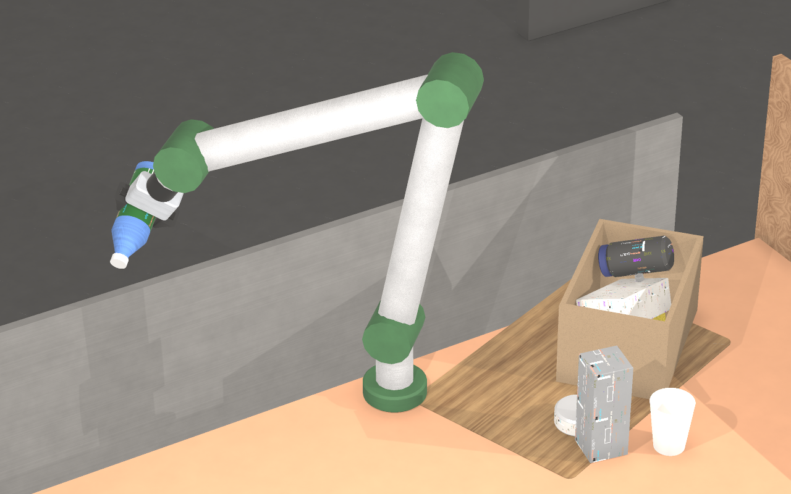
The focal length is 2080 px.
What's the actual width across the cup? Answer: Measured across, the cup comes to 0.07 metres.
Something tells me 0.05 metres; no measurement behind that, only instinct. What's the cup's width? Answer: The true width of the cup is 0.07 metres.
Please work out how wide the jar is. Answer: The width of the jar is 0.06 metres.
